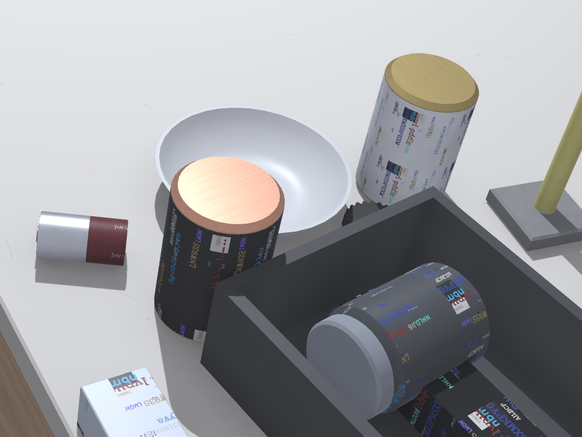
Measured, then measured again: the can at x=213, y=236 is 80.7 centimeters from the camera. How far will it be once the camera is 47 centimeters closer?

33.7 centimeters

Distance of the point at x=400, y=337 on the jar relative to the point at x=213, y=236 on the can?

15 centimeters

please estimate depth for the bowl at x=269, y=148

106.2 centimeters

